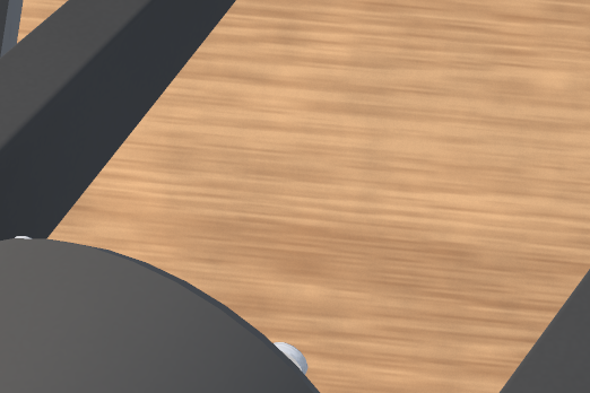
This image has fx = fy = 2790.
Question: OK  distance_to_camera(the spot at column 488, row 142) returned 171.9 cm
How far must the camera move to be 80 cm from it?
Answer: 91.9 cm

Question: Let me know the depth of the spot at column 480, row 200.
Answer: 170.5 cm

